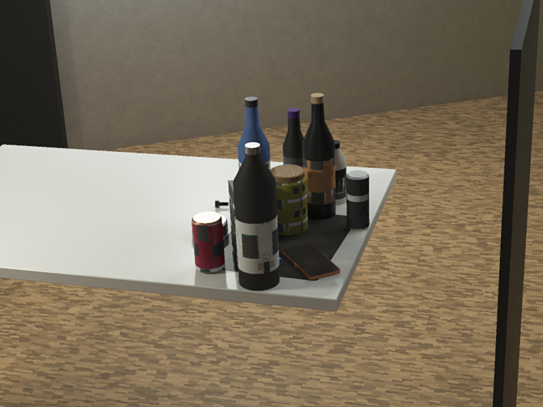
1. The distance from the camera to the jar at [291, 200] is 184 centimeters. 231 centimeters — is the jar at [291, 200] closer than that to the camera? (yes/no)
Yes
